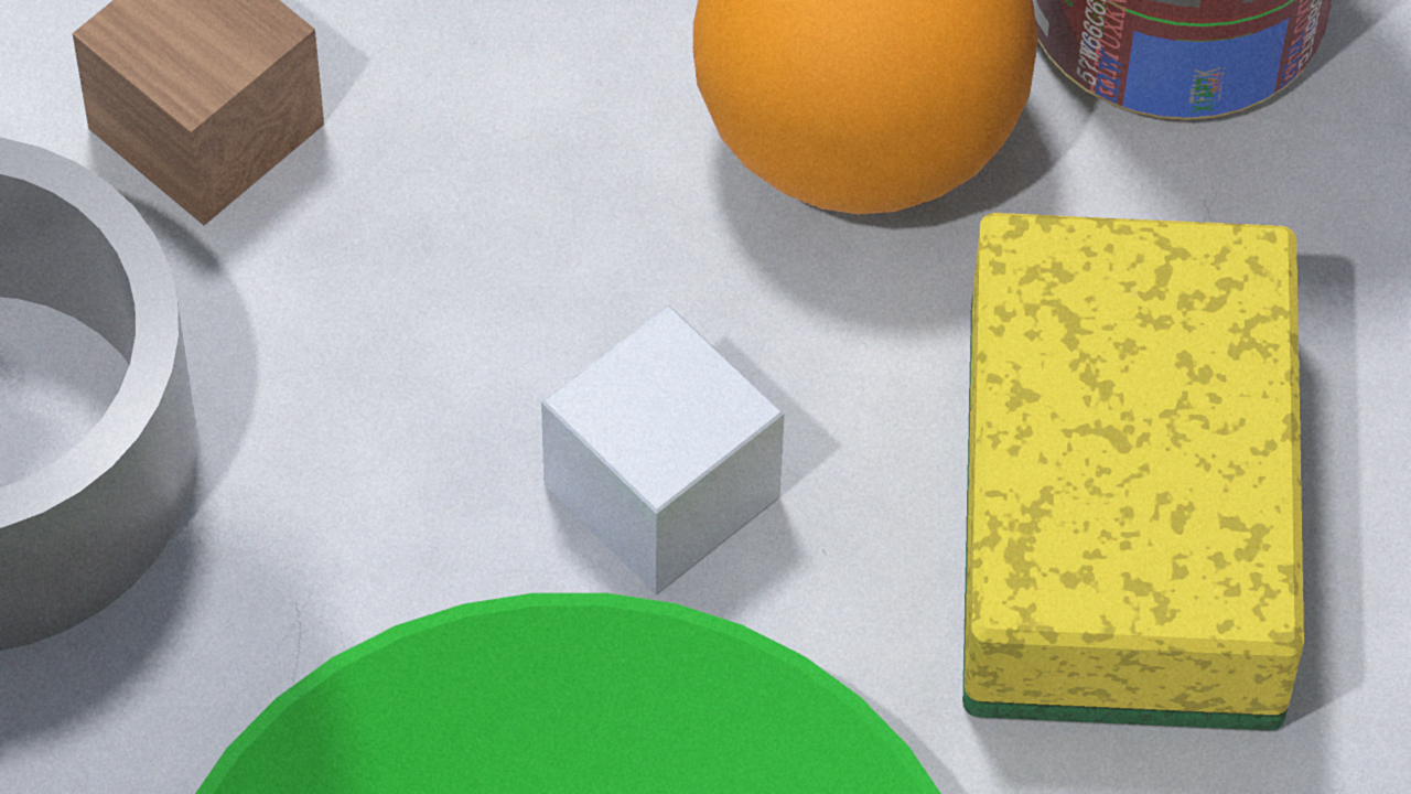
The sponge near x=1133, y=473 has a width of 6.5 cm.
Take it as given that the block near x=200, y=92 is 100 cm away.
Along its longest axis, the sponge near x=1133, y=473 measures 10.2 cm.
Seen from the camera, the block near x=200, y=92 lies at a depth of 100 cm.
